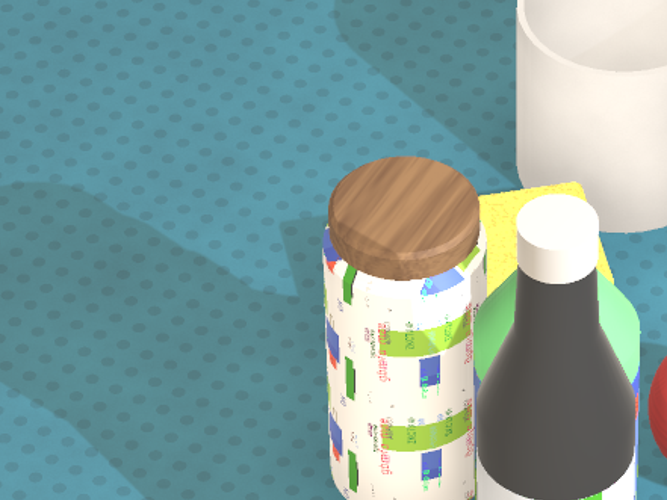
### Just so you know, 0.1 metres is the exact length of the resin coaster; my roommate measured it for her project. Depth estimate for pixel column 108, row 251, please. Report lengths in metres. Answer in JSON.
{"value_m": 2.19}

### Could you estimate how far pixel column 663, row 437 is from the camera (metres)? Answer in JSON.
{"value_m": 2.06}

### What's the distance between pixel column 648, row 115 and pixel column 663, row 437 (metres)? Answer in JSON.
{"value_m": 0.16}

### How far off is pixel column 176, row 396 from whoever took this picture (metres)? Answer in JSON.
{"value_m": 2.13}

